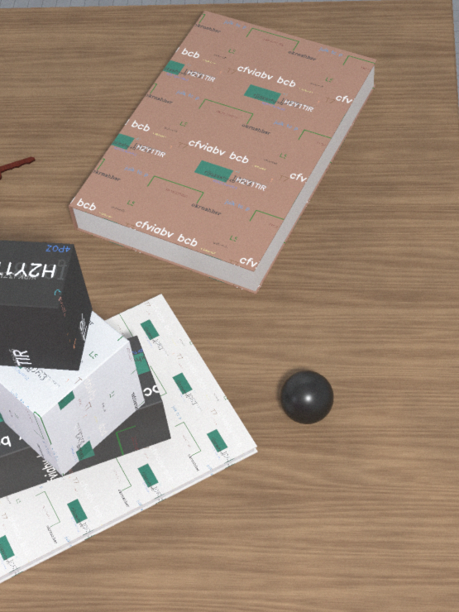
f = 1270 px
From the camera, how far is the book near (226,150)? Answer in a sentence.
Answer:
The book near (226,150) is at a depth of 106.6 centimetres.
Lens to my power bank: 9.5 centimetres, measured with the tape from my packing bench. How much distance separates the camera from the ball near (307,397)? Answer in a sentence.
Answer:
Seen from the camera, the ball near (307,397) lies at a depth of 91.8 centimetres.
